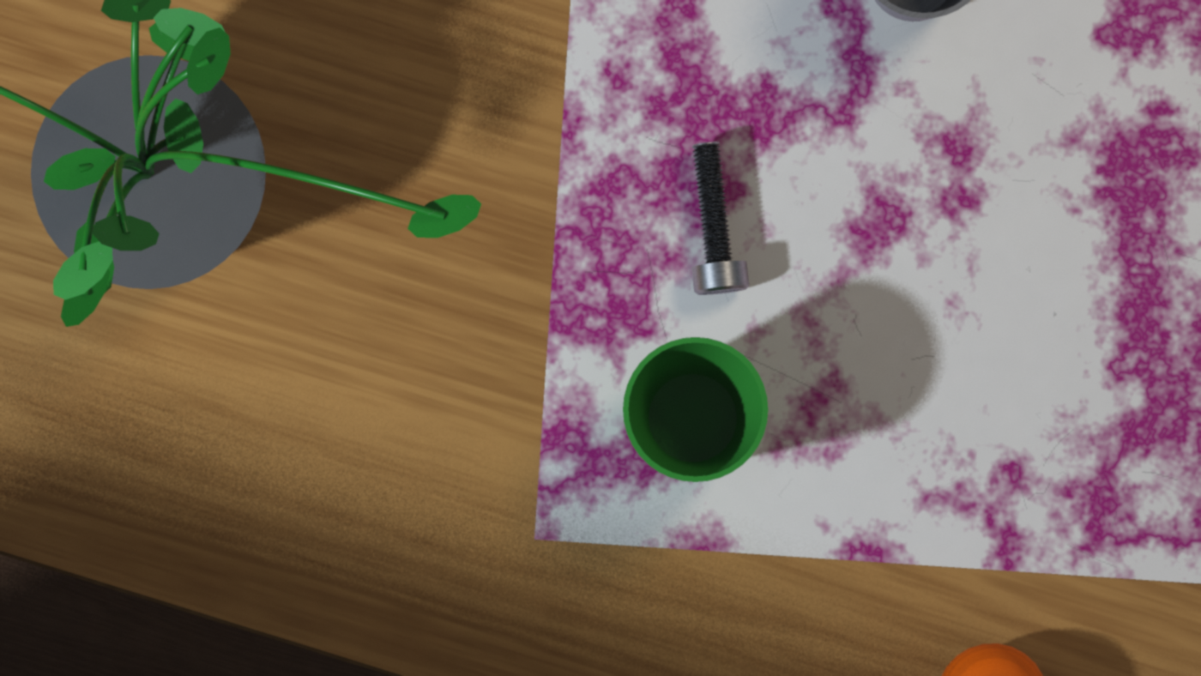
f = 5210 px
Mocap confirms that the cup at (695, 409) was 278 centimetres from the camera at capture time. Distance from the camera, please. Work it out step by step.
Distance from the camera = 278.0 cm (as stated)
No estimate is needed, so the answer is 278.0 cm.
